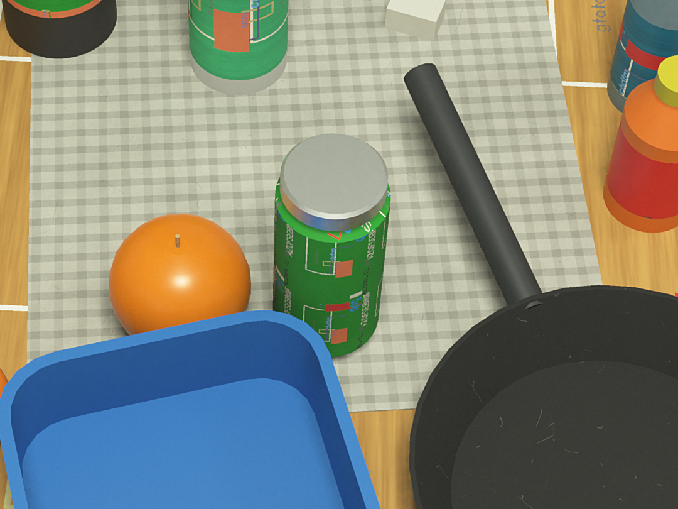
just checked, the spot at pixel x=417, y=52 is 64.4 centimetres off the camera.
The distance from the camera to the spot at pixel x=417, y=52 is 64.4 centimetres.
